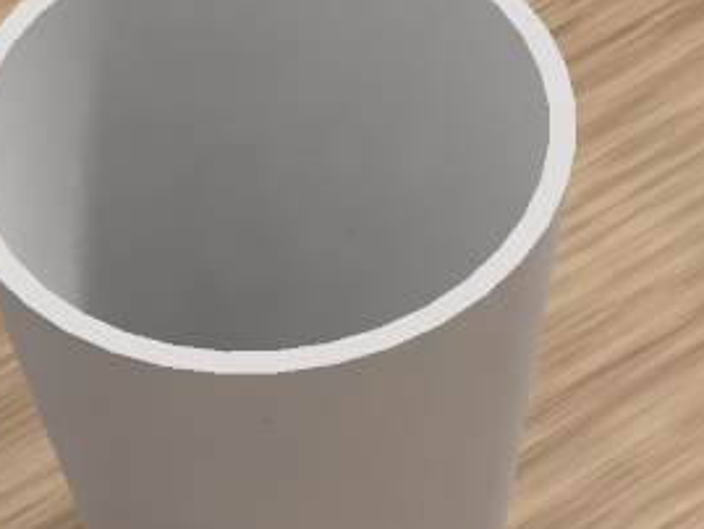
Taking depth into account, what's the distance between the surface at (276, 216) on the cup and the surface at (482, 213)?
3.2 centimeters.
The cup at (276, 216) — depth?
51.9 centimeters.
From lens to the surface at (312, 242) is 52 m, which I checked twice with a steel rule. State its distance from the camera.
Roughly 52.2 centimeters. The 52 m figure must have the wrong number or unit.
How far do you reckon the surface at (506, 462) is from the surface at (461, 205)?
3.3 centimeters.
